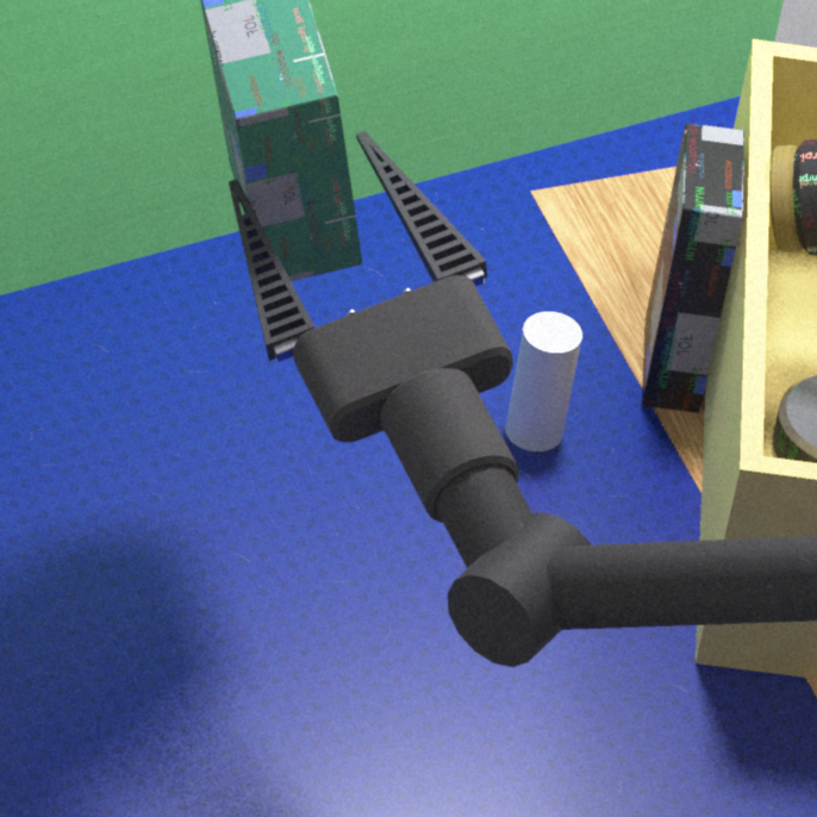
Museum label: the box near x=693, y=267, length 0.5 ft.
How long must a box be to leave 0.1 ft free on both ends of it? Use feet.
0.7 ft
